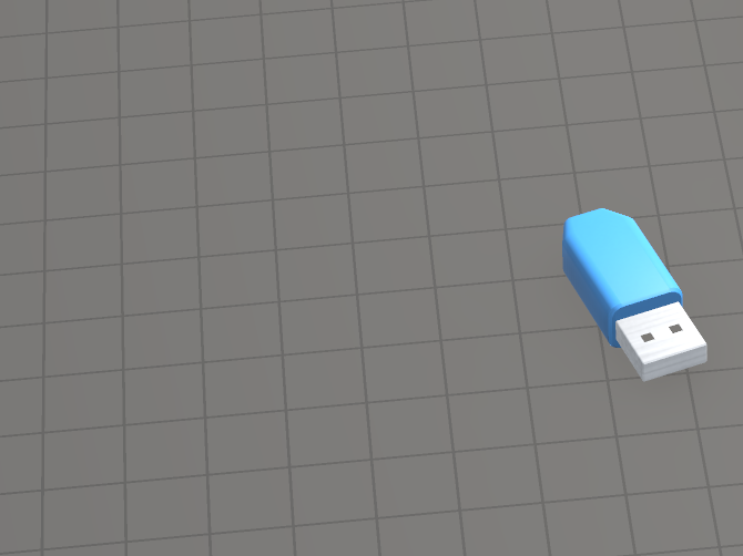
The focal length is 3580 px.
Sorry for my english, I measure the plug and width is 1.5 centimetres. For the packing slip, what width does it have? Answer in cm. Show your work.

Real span ≈ 1.5 cm (your figure)
Answer: 1.5 cm
